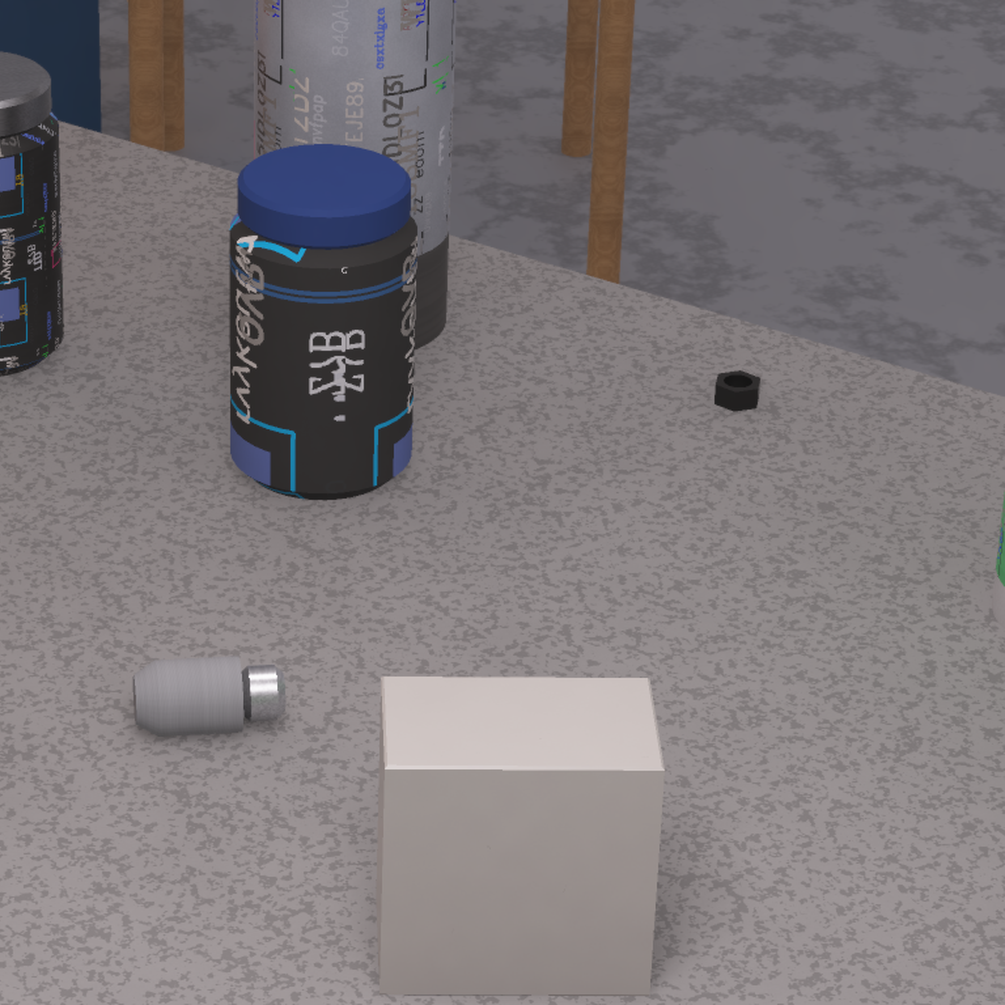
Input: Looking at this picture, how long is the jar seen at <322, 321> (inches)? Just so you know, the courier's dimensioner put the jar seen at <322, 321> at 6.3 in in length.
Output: The answer is 6.3 in.
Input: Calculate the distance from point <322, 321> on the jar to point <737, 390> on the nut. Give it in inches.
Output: Straight line: 9.4 in.
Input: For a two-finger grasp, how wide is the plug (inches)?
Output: 1.2 in
